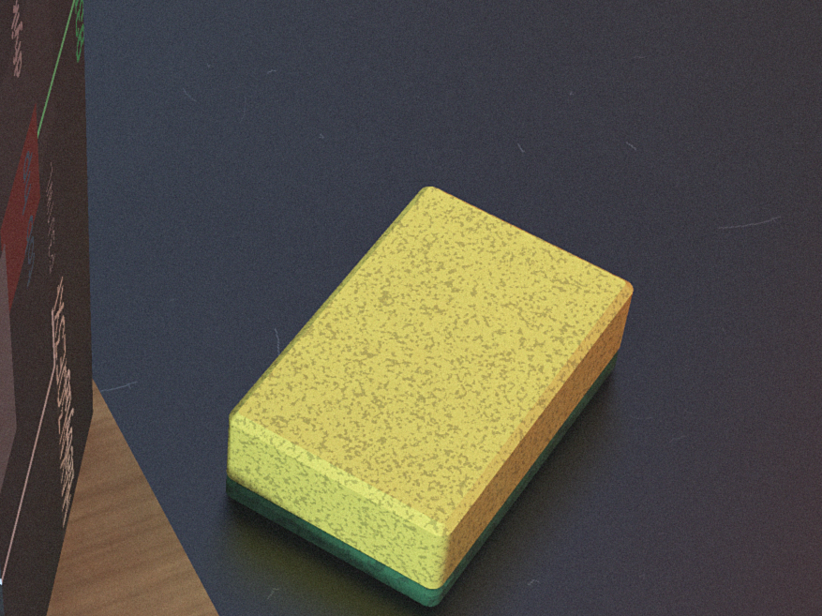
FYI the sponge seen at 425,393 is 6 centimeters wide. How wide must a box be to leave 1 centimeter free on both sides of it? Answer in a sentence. Going by the figure you gave, it's 8 centimeters.
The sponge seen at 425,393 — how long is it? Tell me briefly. 9 centimeters end to end.
